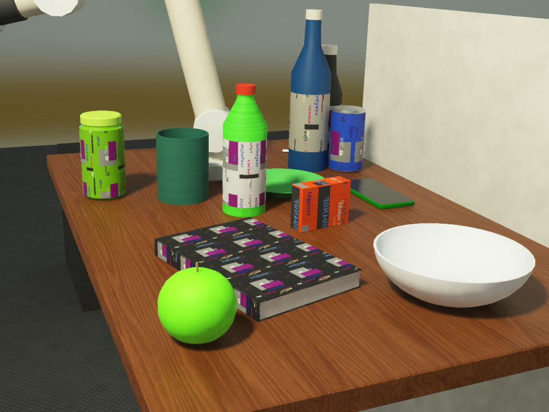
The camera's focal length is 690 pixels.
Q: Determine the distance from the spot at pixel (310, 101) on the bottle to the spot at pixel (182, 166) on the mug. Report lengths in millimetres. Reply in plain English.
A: About 313 mm.
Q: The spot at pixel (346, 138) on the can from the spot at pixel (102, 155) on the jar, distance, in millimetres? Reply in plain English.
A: Roughly 464 mm.
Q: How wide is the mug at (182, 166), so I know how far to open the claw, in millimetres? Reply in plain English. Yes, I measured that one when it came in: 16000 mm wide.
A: 16000 mm can't be right. It looks like about 83 mm.
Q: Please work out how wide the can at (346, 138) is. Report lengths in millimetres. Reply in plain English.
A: Looks like 63 mm.
